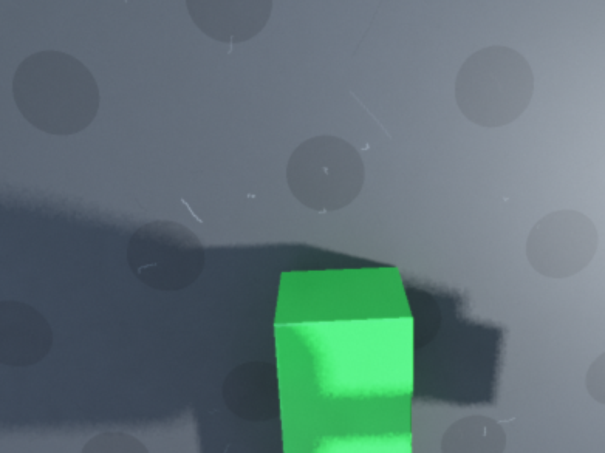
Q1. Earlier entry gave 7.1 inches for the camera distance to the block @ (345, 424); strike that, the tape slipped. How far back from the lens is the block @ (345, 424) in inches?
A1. 6.3 inches

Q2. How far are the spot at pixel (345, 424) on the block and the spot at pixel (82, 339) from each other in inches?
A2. 3.1 inches

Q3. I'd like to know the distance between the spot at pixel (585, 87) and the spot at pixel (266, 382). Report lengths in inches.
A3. 4.7 inches

